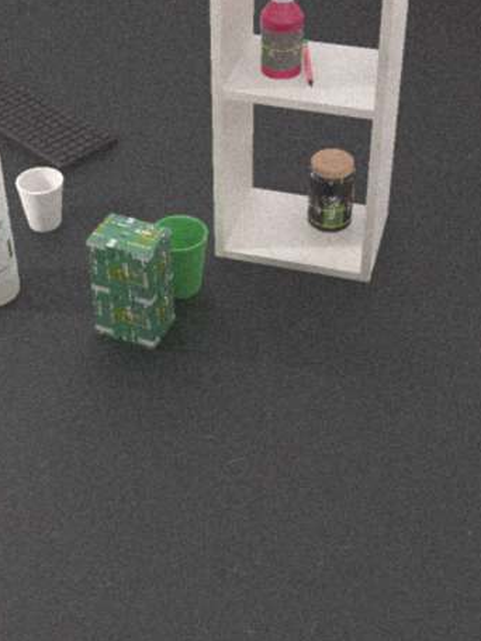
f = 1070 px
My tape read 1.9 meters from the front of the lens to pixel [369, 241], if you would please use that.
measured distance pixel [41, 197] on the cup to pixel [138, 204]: 0.2 meters
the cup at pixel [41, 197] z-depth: 2 meters
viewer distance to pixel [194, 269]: 1.9 meters
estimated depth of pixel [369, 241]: 1.9 meters
